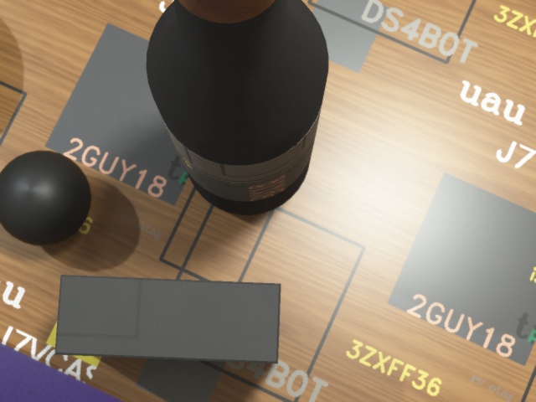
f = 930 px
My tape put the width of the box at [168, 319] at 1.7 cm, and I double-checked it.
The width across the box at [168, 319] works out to 1.7 cm.
